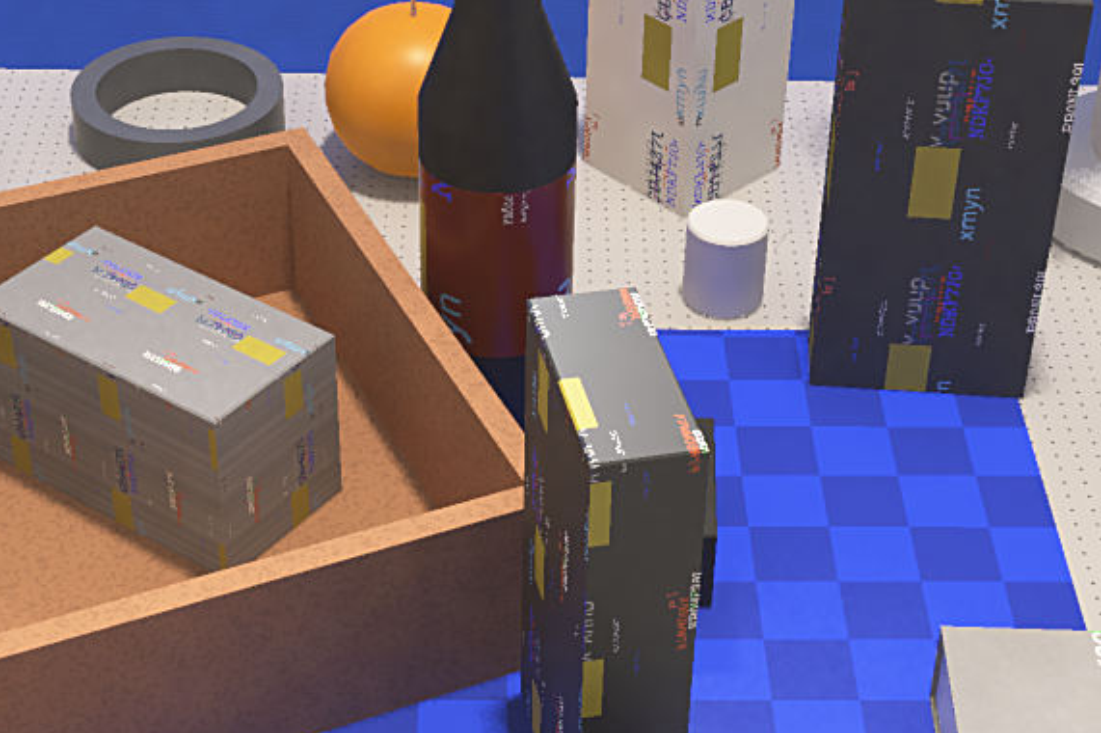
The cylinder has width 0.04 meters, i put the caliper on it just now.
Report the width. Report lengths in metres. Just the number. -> 0.04
